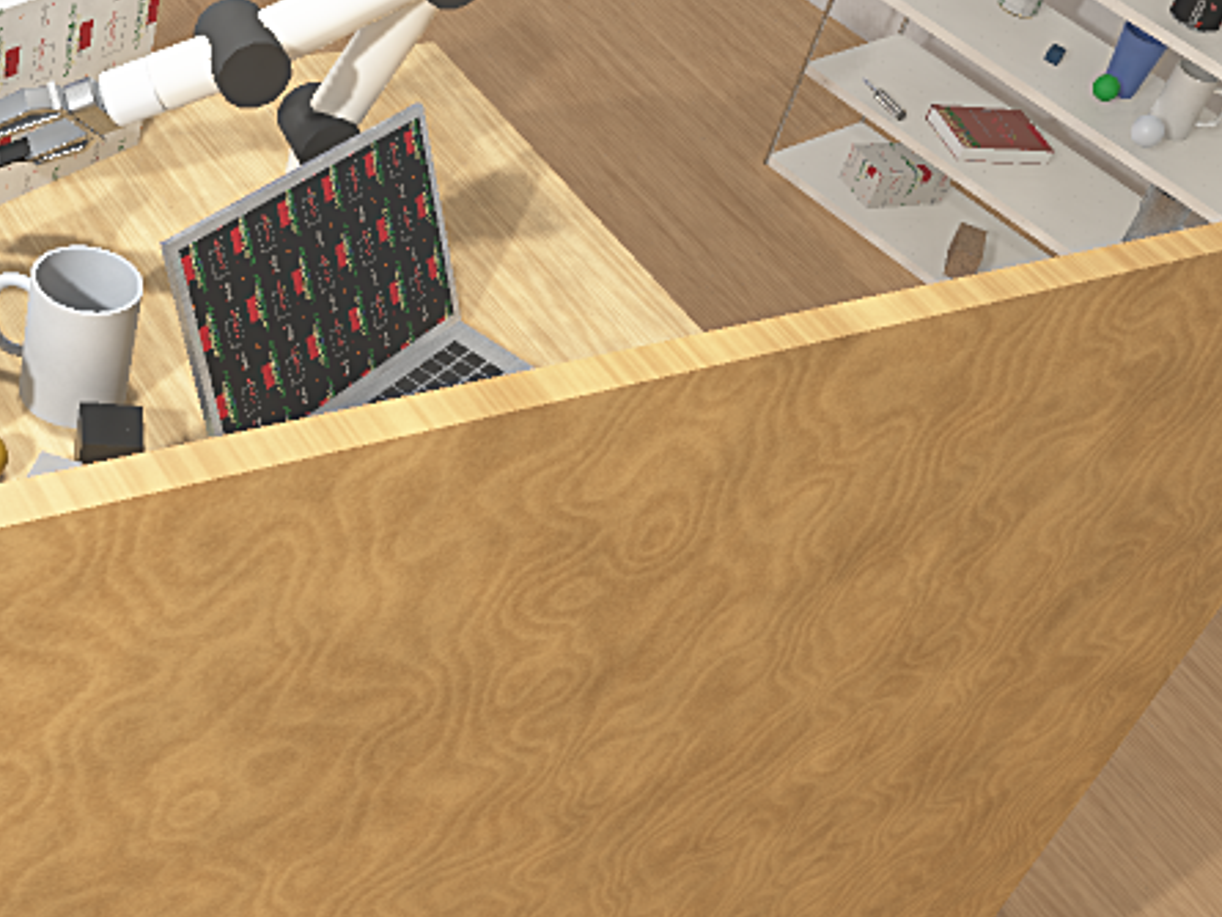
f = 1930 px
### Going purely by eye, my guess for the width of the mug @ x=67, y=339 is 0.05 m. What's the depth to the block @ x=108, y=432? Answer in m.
About 1.44 m from the camera.

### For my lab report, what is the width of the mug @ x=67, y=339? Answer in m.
0.1 m or so.

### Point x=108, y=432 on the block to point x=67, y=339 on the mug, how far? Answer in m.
That's roughly 0.08 m.

